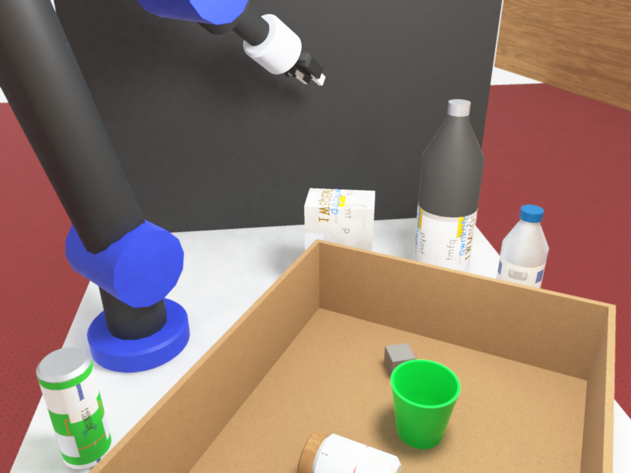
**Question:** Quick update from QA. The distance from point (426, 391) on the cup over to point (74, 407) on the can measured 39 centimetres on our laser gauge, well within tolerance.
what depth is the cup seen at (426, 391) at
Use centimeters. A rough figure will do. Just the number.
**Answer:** 68

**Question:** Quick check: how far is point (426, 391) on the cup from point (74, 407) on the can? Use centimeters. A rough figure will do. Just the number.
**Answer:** 39

